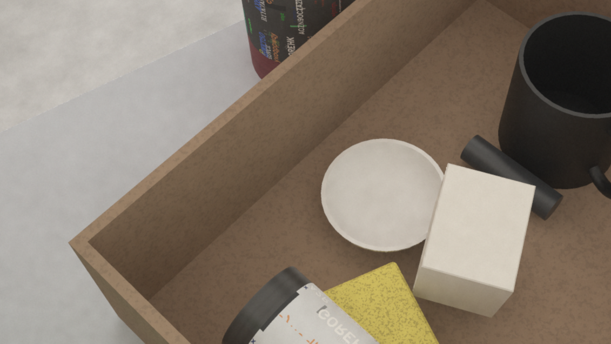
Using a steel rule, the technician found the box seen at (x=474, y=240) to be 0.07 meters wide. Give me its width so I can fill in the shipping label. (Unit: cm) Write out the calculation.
True size = 7.0 cm (given)
So the width is 7.0 cm.
